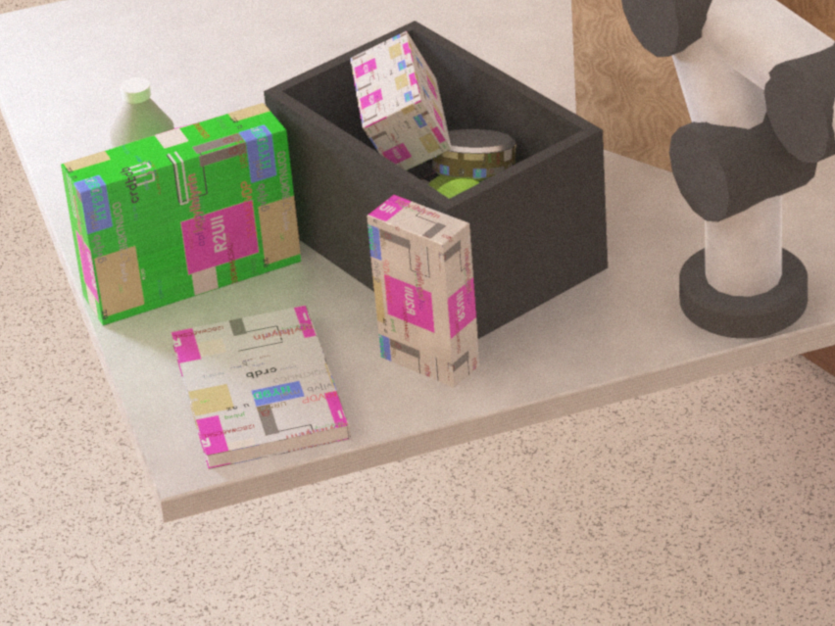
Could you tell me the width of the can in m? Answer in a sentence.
Measured across, the can comes to 0.08 m.
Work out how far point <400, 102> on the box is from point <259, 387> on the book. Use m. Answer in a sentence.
Between point <400, 102> on the box and point <259, 387> on the book, the distance is 0.32 m.
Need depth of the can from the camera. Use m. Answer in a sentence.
Along the camera's viewing axis, the can is 2.79 m out.
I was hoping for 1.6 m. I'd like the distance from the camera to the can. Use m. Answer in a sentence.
The camera sees the can at a depth of 2.79 m.
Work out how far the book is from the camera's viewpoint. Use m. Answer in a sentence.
The scene depth at the book is 2.69 m.
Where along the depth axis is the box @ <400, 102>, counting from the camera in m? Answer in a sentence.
Seen from the camera, the box @ <400, 102> lies at a depth of 2.76 m.
